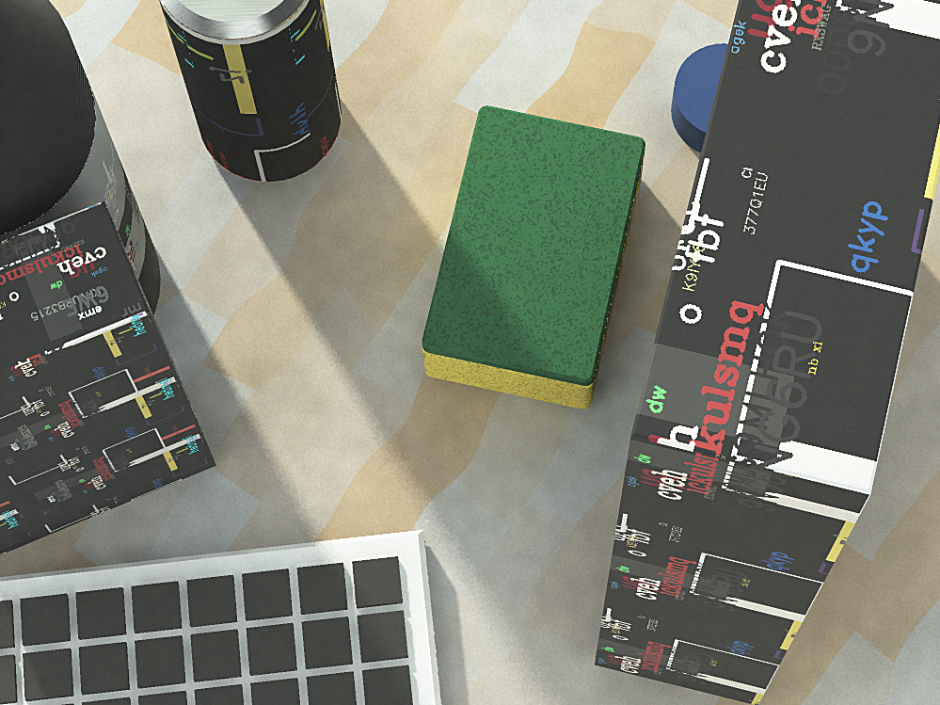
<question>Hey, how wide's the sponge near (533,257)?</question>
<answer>62 millimetres</answer>
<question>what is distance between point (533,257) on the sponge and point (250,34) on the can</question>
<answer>138 millimetres</answer>
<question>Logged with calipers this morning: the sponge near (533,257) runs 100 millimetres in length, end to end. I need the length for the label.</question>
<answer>100 millimetres</answer>
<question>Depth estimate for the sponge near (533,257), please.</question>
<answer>886 millimetres</answer>
